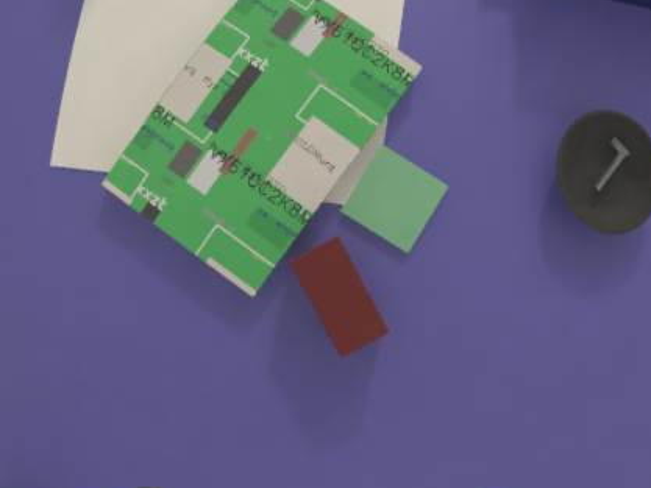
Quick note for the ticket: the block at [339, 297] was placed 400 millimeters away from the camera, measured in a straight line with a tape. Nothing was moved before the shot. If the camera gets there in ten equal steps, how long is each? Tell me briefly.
That would be 40 millimeters.

